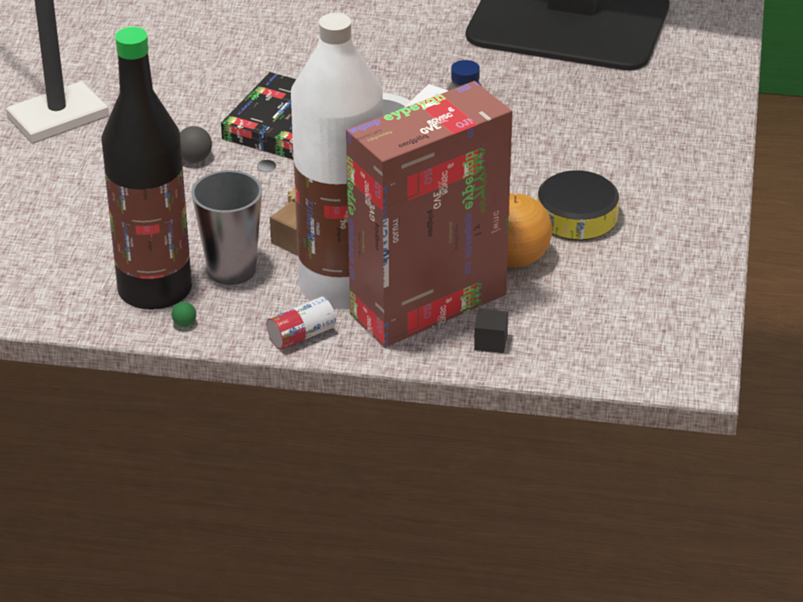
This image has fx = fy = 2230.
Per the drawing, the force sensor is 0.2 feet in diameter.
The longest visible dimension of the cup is 0.4 feet.
